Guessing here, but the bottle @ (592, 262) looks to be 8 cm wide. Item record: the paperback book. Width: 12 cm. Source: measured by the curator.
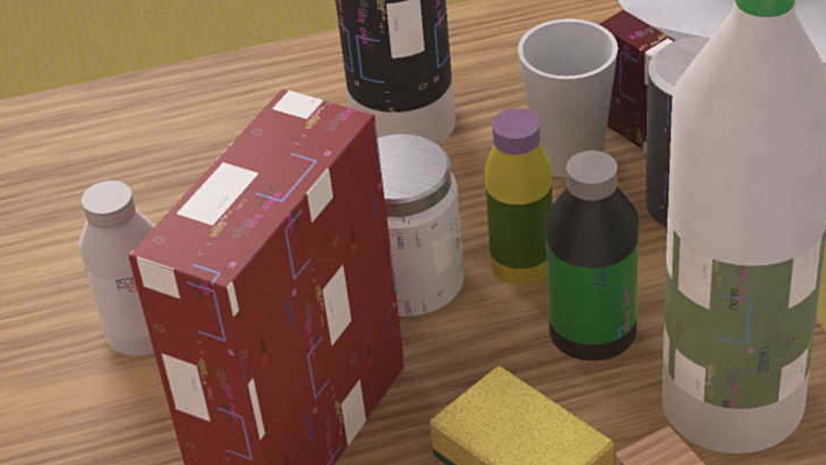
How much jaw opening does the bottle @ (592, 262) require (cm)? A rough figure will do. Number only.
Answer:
5
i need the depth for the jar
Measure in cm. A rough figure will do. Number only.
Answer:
106
